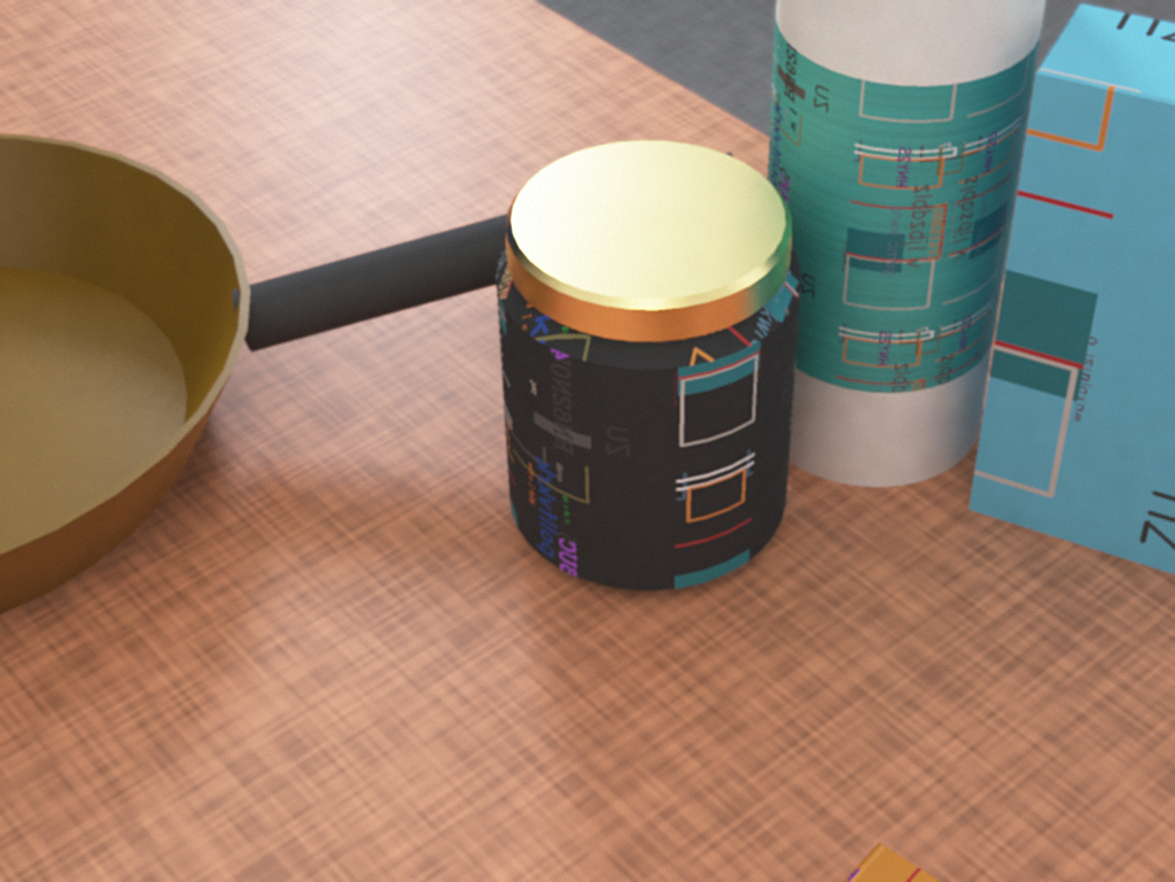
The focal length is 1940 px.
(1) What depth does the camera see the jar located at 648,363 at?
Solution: around 53.3 cm
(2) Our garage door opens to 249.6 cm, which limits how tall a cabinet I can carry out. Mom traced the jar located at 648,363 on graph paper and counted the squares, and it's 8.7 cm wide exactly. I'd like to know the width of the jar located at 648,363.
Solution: 8.7 cm
